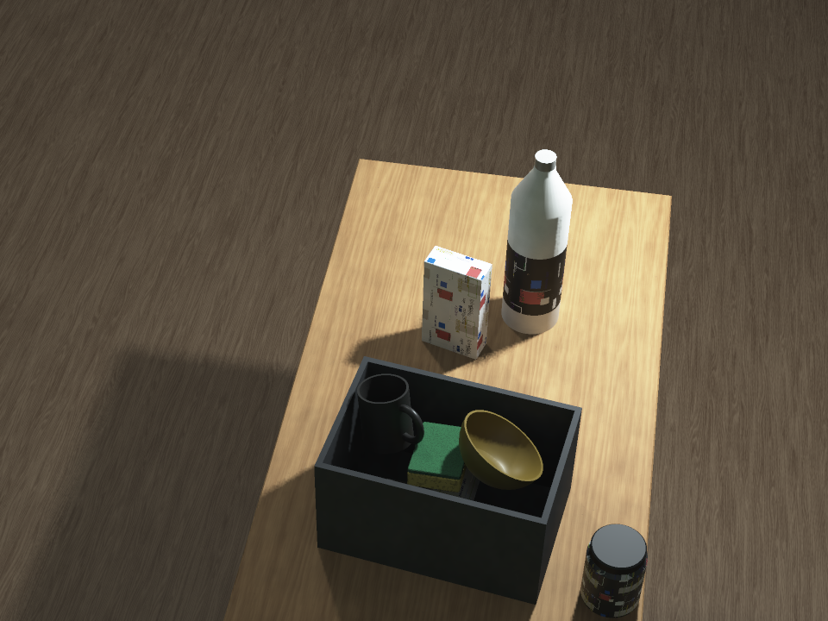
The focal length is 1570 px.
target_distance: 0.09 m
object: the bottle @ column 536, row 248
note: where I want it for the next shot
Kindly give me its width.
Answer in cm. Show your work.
Distance from the camera ~ 228.0 cm
Endpoints: (507, 239), (567, 244)
Apparent size = sqrt((567 - 507)**2 + (244 - 239)**2) = 60 px
Physical size = distance from the camera * apparent size / focal length = 228.0 * 60 / 1570 = 8.7 cm
